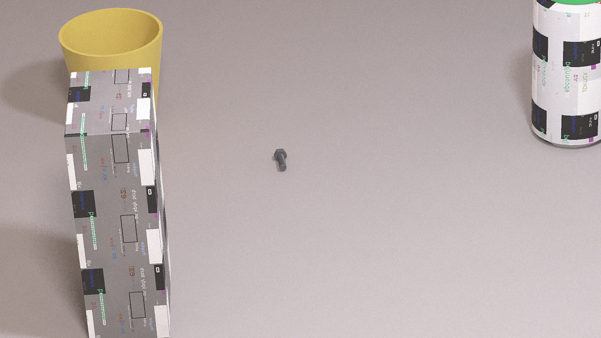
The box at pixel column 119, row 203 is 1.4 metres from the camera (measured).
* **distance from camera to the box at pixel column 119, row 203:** 1.4 metres
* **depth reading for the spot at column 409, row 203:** 1.6 metres
